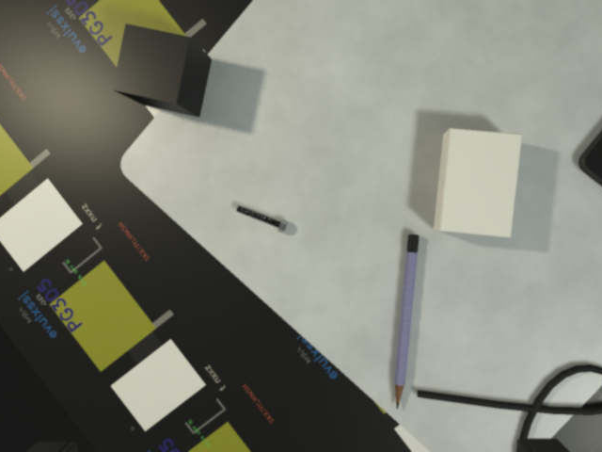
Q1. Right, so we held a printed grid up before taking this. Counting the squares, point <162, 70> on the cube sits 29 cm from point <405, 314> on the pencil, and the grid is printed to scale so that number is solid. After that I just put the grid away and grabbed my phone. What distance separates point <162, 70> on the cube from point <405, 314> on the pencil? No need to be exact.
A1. 29 cm

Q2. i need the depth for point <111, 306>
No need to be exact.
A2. ~45 cm

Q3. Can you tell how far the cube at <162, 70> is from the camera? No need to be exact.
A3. ~38 cm

